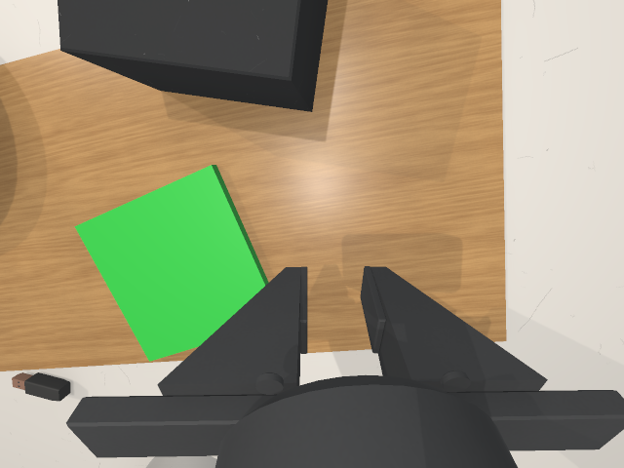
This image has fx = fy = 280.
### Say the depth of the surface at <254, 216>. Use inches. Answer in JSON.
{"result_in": 6.6}

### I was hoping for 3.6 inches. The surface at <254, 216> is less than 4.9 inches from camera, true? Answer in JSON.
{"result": false}

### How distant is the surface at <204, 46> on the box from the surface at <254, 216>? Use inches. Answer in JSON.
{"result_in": 3.5}

